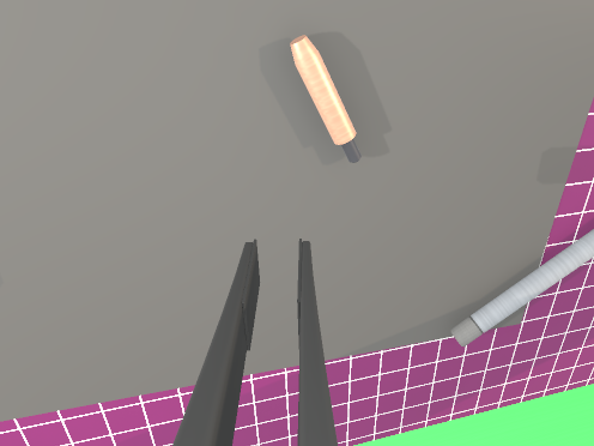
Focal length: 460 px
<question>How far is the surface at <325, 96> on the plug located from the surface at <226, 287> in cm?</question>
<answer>9.4 cm</answer>
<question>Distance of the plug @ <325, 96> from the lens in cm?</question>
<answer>16.3 cm</answer>
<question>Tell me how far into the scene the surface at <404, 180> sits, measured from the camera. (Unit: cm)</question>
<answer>19.9 cm</answer>
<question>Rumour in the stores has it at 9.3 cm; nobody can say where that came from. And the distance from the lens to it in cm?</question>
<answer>19.9 cm</answer>
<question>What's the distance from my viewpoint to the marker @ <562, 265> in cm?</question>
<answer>23.6 cm</answer>
